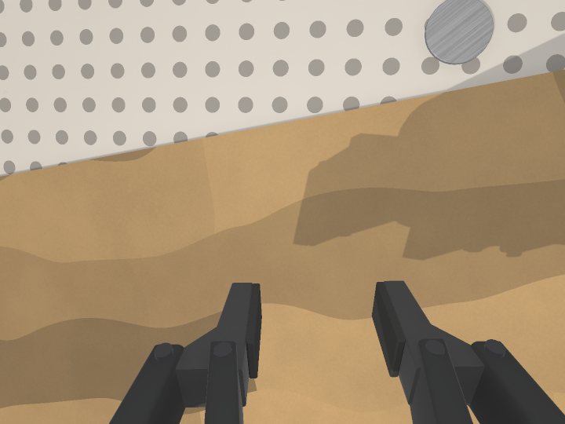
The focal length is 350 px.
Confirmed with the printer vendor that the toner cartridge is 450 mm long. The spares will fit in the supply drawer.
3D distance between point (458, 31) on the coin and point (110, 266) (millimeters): 174
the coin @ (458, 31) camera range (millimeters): 127
